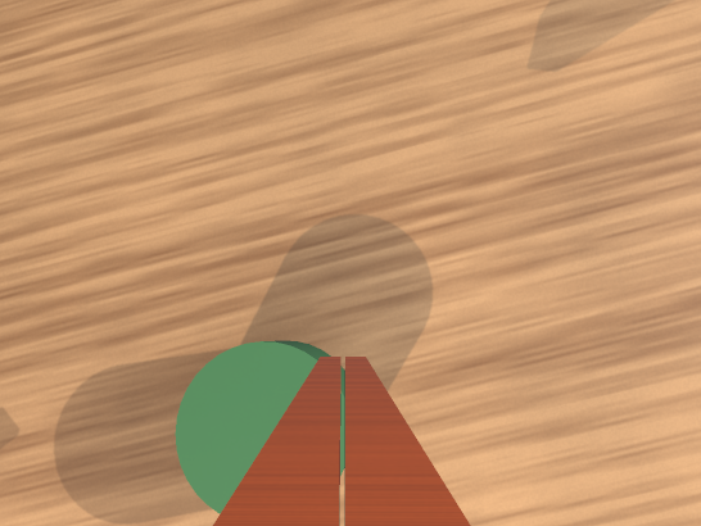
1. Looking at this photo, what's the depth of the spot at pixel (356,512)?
2.9 inches
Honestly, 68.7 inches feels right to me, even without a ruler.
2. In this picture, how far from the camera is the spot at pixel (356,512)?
2.9 inches
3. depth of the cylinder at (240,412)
6.2 inches
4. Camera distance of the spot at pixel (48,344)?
7.7 inches
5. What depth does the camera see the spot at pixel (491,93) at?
7.6 inches
